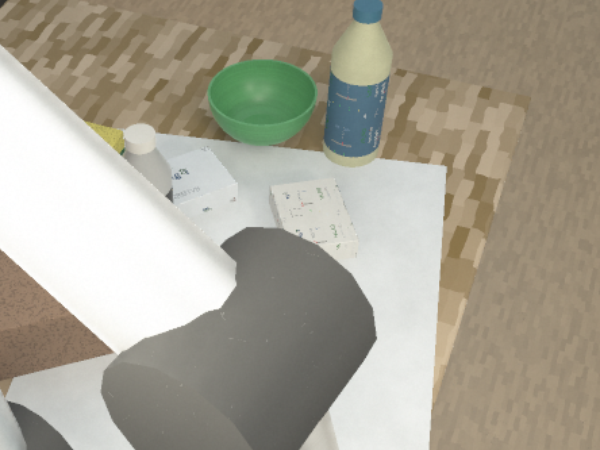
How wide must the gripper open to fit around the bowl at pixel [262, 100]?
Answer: Approx. 124 millimetres
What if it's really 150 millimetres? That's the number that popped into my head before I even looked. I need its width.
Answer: Approx. 124 millimetres
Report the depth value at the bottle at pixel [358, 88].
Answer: Approx. 1018 millimetres
